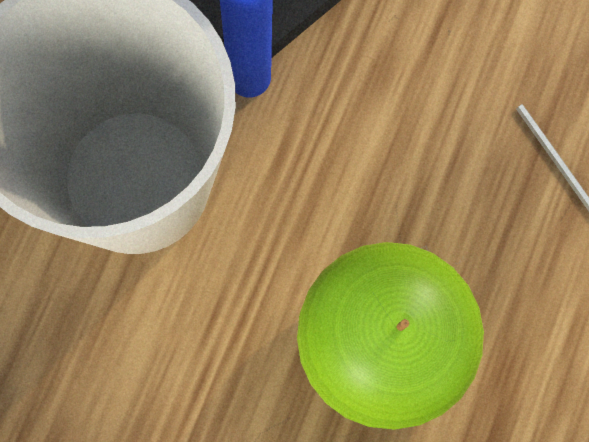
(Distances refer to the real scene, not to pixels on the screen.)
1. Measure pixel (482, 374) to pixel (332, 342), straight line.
76 millimeters
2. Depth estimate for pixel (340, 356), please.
318 millimeters
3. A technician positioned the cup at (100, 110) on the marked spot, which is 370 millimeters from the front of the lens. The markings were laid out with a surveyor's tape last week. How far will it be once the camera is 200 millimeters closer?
170 millimeters
